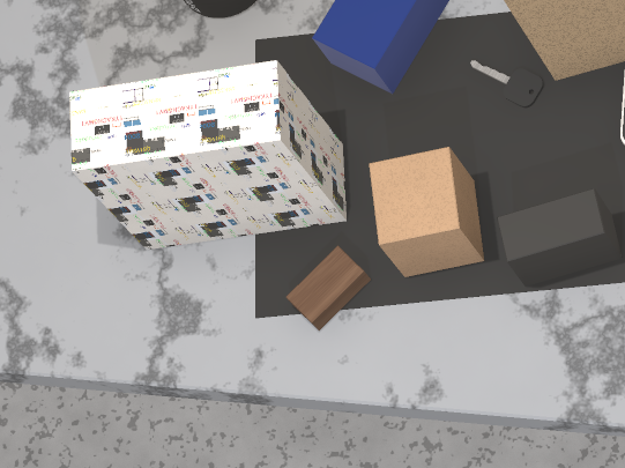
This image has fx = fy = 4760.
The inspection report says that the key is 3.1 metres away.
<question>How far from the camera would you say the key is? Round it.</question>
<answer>3.1 metres</answer>
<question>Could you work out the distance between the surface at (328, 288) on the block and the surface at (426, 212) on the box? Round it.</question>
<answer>0.1 metres</answer>
